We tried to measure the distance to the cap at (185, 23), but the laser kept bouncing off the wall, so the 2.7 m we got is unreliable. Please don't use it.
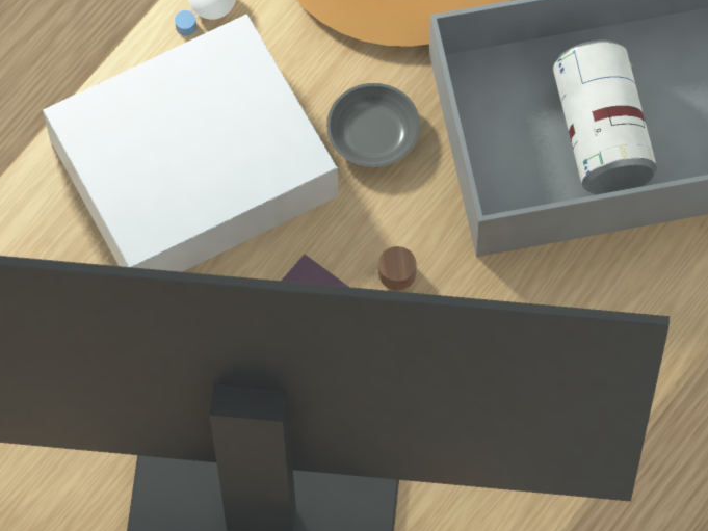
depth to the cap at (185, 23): 2.8 m
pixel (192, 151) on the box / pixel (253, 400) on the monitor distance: 0.4 m
